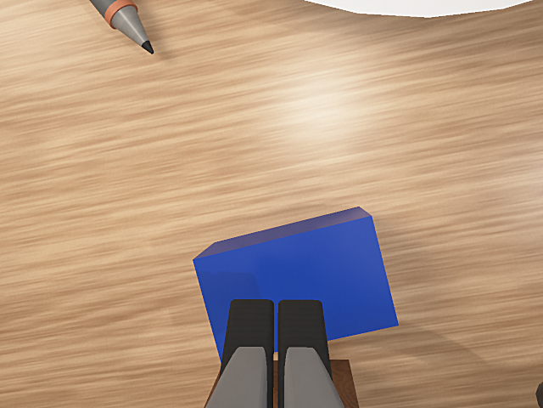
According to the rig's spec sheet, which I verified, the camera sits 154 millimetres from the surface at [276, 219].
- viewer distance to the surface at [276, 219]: 154 millimetres.
